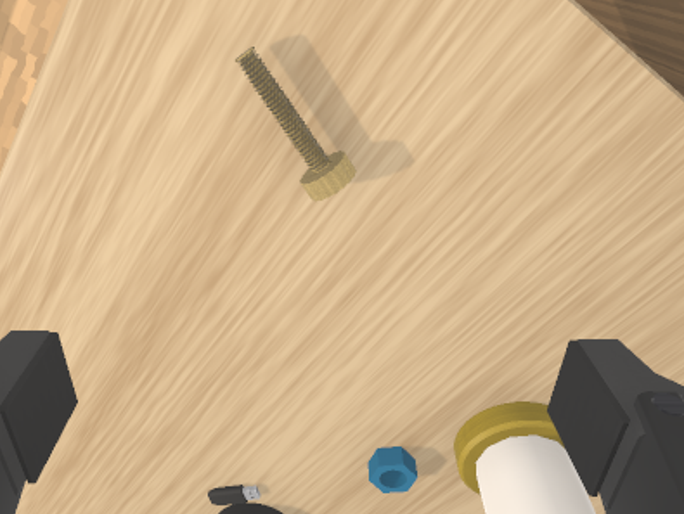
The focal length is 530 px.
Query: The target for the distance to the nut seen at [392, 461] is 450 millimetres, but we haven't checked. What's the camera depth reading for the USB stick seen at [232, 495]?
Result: 440 millimetres
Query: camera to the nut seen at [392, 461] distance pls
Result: 407 millimetres
